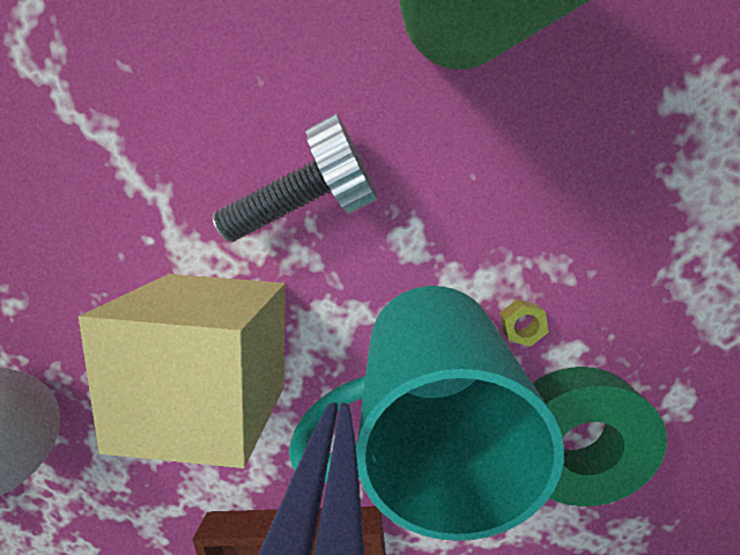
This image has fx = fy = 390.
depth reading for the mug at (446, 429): 0.182 m
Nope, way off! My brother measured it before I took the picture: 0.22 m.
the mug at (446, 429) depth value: 0.22 m
